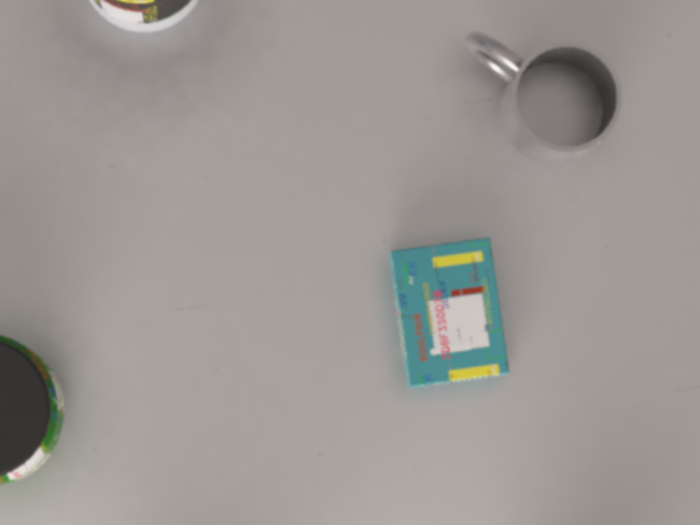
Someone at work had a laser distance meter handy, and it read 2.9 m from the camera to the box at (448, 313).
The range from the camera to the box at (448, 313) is 2.9 m.
